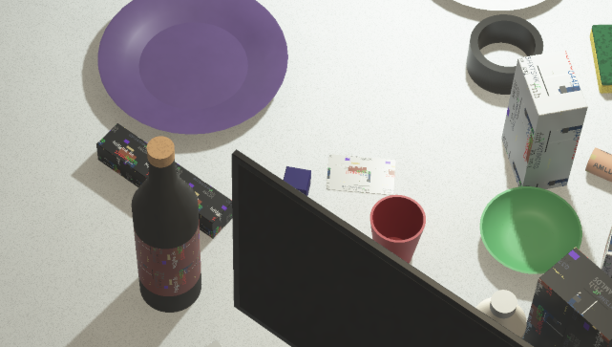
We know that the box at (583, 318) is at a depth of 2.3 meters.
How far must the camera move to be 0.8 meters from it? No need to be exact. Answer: 1.5 meters.
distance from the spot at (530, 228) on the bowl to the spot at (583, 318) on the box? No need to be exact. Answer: 0.3 meters.
